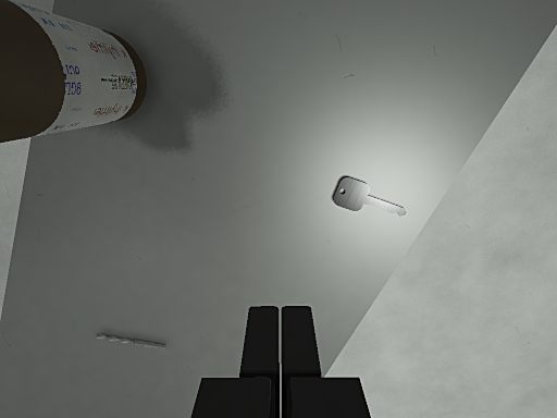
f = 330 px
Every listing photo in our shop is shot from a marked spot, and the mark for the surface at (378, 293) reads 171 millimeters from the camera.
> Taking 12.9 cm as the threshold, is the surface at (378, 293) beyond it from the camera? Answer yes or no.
Yes.
